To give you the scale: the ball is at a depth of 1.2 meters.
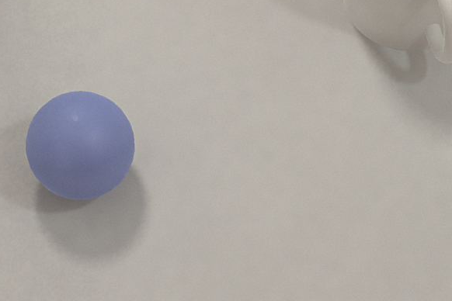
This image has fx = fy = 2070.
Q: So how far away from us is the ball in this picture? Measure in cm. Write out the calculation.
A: Depth ~ 120.0 cm (given)
So the depth is 120.0 cm.
